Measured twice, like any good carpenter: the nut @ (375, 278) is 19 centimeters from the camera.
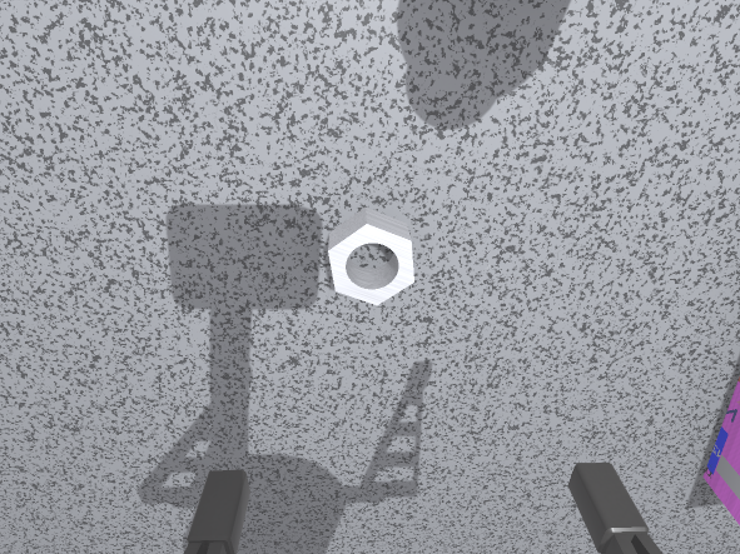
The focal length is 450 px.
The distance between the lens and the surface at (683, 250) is 19.9 centimeters.
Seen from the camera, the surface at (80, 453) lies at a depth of 25.1 centimeters.
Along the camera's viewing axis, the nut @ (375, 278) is 19 centimeters out.
